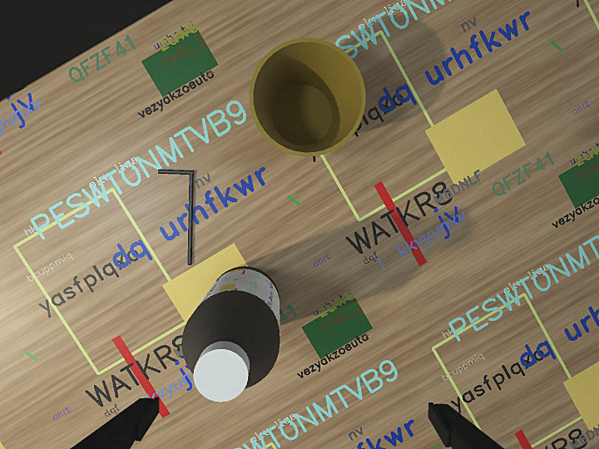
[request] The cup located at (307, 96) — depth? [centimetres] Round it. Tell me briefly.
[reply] Close to 40 centimeters.
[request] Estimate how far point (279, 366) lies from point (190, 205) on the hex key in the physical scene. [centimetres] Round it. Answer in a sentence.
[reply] That's roughly 17 centimeters.
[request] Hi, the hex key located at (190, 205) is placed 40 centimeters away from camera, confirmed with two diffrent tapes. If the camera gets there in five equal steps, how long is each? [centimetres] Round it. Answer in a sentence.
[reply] That comes to 8 centimeters.
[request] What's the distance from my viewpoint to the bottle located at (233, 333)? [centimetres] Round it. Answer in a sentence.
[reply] The camera is 27 centimeters from the bottle located at (233, 333).
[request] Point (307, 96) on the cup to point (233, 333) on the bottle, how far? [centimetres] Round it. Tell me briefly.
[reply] Straight line: 23 centimeters.
